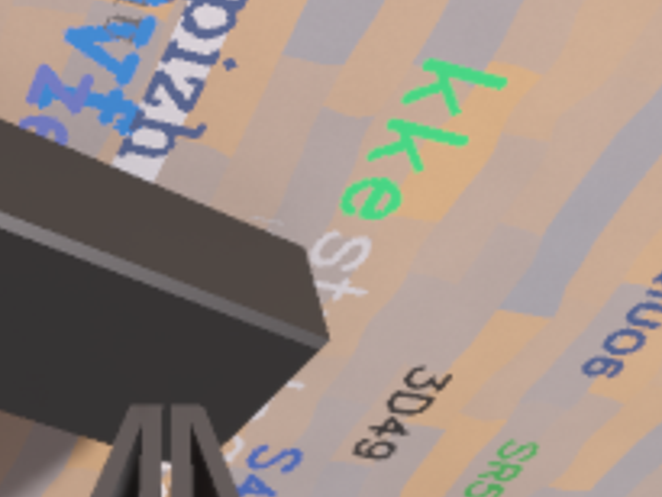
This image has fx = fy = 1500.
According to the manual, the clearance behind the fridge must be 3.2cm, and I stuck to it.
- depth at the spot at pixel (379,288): 23.9cm
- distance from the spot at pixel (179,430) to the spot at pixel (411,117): 8.9cm
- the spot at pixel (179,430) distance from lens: 13.7cm
